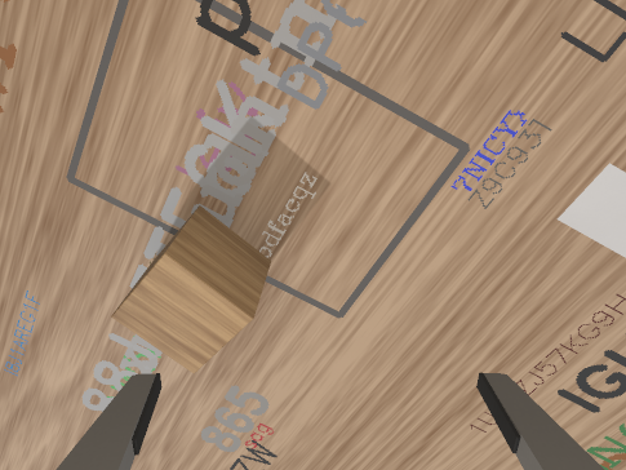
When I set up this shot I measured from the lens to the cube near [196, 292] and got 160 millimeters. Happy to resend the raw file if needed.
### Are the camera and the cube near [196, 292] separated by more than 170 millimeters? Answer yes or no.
No

